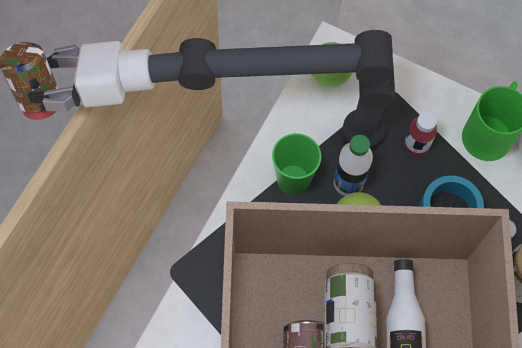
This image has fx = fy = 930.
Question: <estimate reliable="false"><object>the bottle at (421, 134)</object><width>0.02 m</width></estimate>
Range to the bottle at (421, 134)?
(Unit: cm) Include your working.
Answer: True size ≈ 4.3 cm
Opposite edges: (409, 128), (433, 139)
Size in pixels = √((433 - 409)² + (139 - 128)²) = 26 px
Distance = focal length · true size / size in pixels = 930 · 4.3 / 26 = 153.8 cm
